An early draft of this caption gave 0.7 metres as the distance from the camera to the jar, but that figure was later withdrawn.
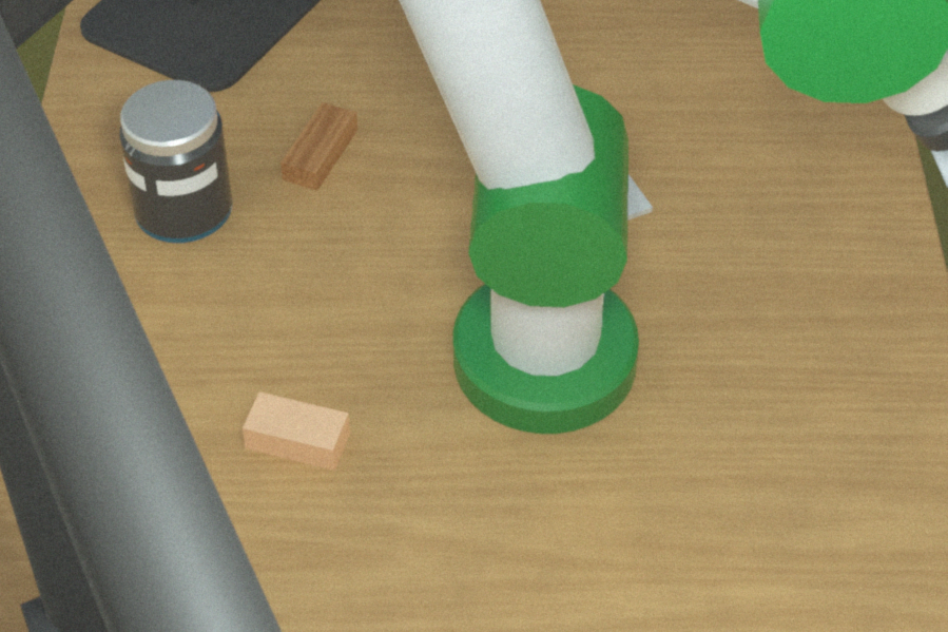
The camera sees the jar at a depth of 1.43 metres.
